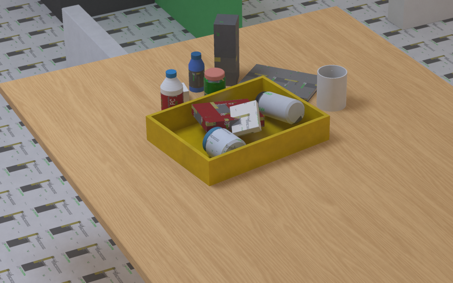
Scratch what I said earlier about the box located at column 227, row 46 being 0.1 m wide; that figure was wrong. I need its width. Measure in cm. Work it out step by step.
Distance from the camera ~ 370.5 cm
Endpoints: (214, 50), (239, 49)
Size in the image = sqrt((239 - 214)**2 + (50 - 49)**2) = 25 px
Focal length ~ 1270 px
Physical size = distance from the camera * size in the image / focal length = 370.5 * 25 / 1270 = 7.3 cm
